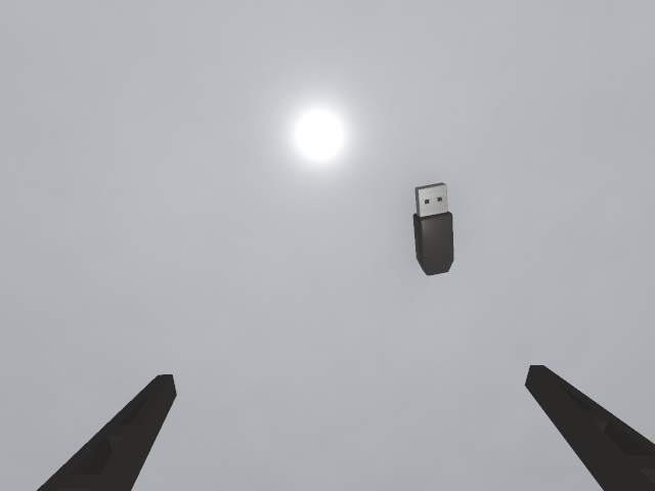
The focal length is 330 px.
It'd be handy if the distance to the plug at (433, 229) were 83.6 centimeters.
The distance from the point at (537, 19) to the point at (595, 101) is 4.2 centimeters.
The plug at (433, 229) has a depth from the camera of 13.8 centimeters.
